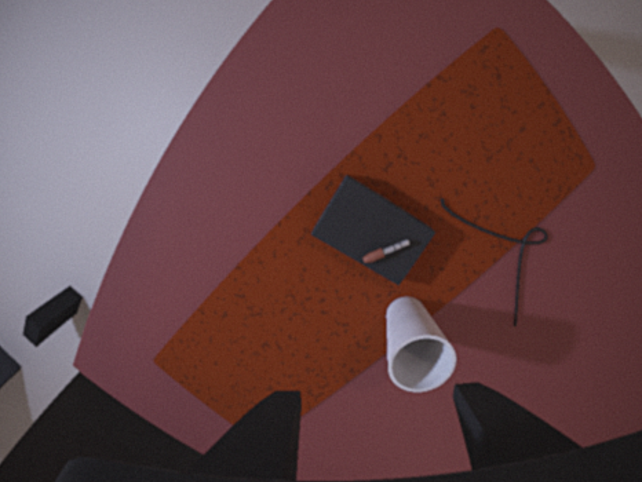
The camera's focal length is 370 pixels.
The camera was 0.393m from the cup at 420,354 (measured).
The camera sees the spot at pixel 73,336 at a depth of 1.615m.
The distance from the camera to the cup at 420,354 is 0.393m.
